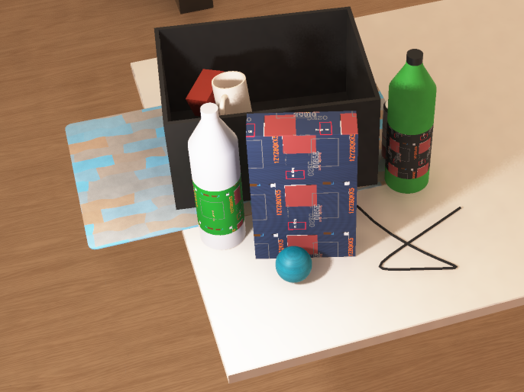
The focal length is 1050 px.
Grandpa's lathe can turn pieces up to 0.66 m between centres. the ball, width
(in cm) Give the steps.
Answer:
Distance from the camera ≈ 188.2 cm
Opposite edges: (280, 277), (306, 251)
Size in the image = √((306 - 280)² + (277 - 251)²) = 37 px
Real size = distance from the camera · size in the image / focal length = 188.2 · 37 / 1050 = 6.6 cm
